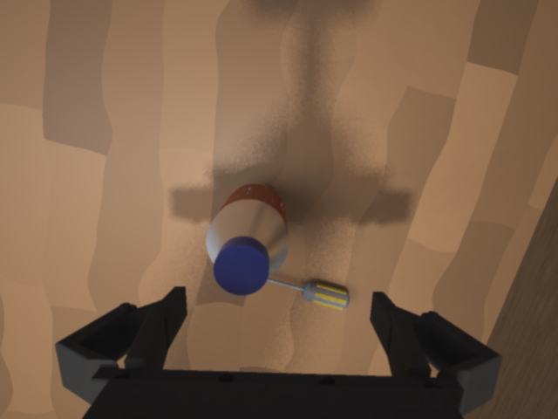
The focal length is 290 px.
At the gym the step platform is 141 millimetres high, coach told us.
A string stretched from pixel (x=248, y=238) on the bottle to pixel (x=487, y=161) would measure 242 millimetres.
